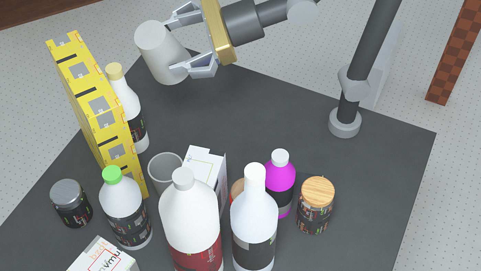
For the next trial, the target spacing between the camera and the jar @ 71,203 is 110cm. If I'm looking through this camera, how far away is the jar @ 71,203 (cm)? About 95.7cm.
